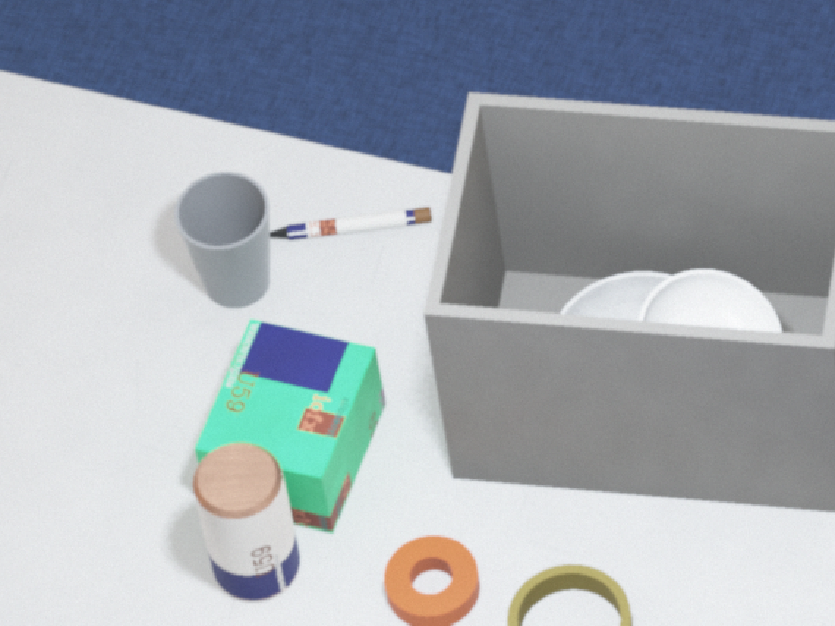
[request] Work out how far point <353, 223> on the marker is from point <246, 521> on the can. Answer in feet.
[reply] 1.2 feet
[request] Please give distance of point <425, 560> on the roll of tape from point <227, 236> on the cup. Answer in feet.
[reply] 1.1 feet
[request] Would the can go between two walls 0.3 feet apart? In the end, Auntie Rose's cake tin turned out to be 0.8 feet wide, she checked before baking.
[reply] Yes
